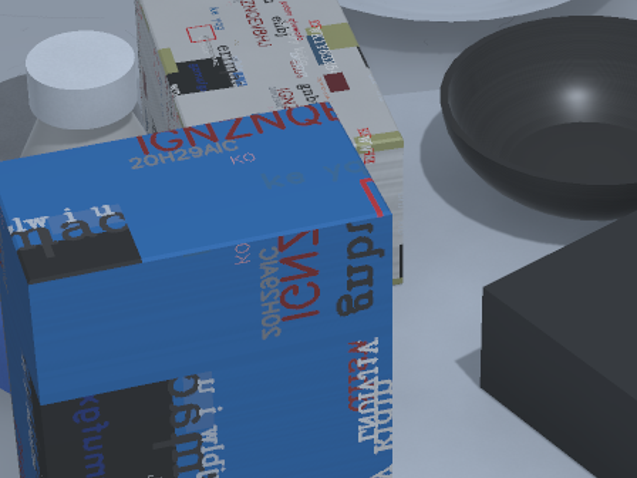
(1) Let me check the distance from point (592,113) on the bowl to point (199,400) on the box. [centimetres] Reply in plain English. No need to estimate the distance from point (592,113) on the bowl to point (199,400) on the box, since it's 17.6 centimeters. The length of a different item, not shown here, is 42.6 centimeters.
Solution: Between point (592,113) on the bowl and point (199,400) on the box, the distance is 17.6 centimeters.
